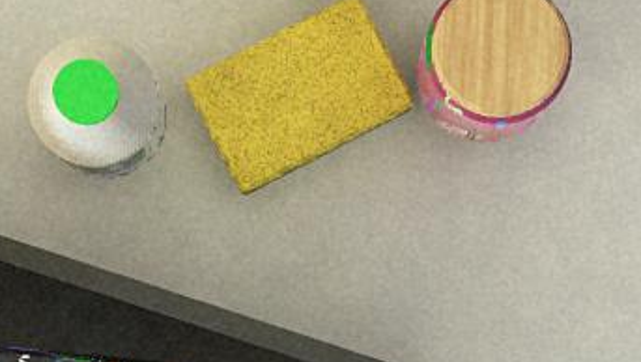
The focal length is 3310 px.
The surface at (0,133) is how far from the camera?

168cm or so.

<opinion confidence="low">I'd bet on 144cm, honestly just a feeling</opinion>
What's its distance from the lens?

That's 168cm.

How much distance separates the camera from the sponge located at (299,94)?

Looks like 165cm.

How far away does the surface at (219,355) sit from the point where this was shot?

Close to 167cm.

